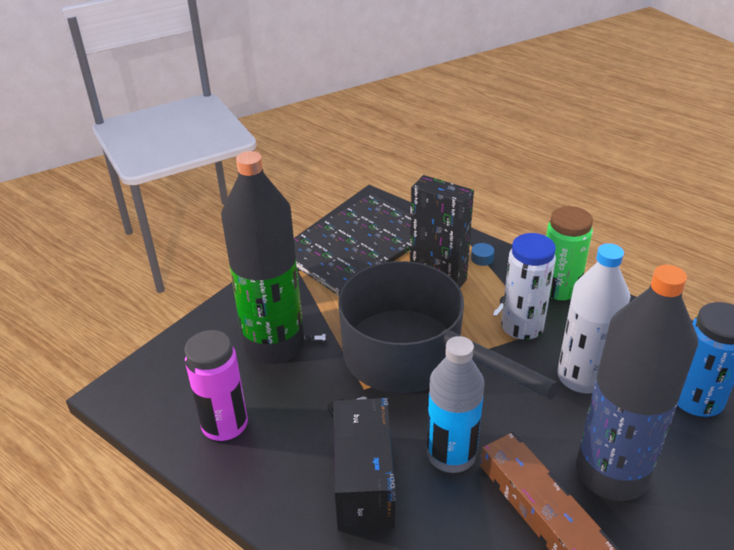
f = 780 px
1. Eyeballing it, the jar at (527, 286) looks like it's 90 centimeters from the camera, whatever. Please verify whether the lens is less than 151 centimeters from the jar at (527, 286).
yes
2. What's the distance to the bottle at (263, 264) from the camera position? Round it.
99 centimeters
